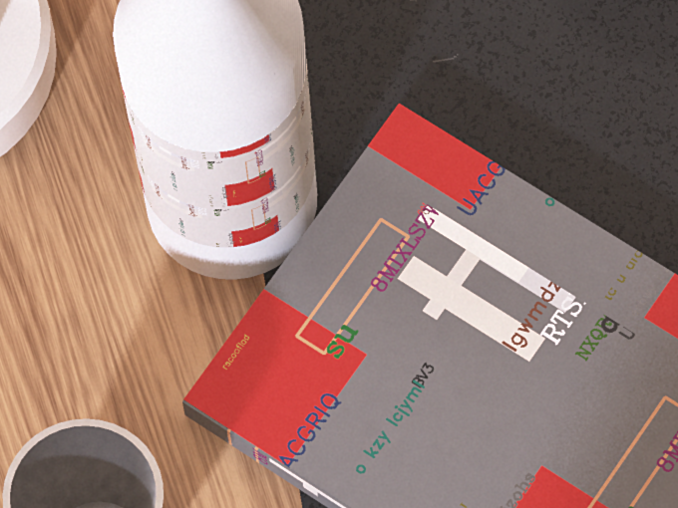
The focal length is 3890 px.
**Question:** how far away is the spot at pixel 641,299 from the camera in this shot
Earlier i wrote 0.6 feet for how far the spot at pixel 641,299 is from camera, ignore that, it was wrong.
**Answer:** Around 5.5 feet.

